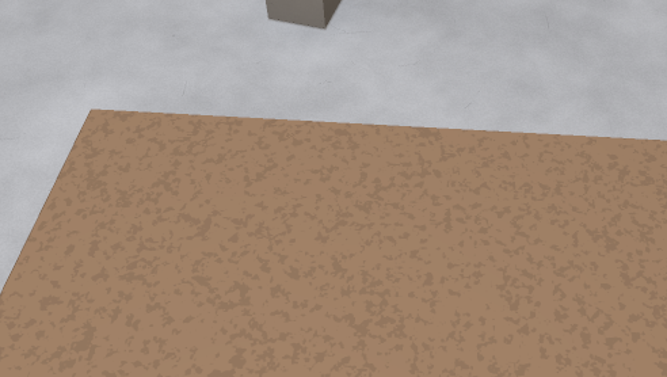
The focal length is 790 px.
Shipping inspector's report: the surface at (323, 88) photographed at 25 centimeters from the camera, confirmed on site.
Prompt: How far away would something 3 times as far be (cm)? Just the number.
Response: 75

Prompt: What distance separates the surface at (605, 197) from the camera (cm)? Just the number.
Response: 13

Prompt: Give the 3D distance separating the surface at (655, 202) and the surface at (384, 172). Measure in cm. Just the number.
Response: 5

